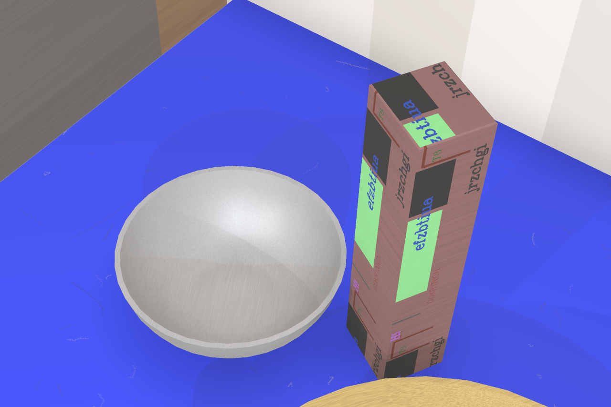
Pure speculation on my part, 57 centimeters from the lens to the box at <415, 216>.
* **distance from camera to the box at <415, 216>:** 44.9 centimeters
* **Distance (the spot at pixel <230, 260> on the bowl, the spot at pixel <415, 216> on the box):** 18.9 centimeters
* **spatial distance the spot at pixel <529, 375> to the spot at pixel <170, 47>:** 146.1 centimeters
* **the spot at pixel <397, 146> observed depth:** 43.3 centimeters
